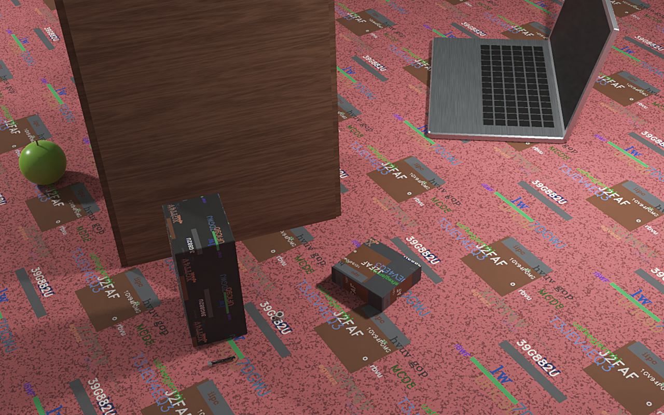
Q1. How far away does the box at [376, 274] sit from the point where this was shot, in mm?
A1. around 1101 mm

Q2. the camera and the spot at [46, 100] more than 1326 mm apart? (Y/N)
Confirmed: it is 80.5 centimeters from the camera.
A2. N

